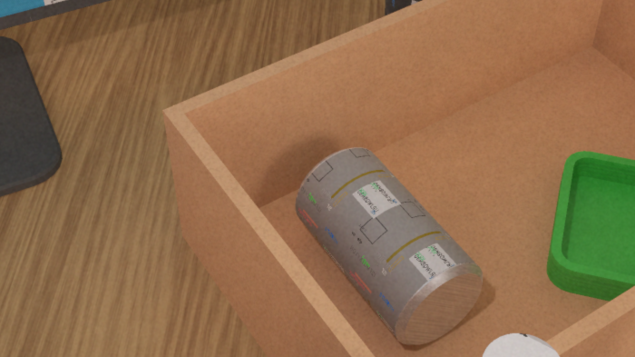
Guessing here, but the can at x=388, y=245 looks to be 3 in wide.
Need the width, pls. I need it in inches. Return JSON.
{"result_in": 2.5}
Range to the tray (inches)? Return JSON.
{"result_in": 28.2}
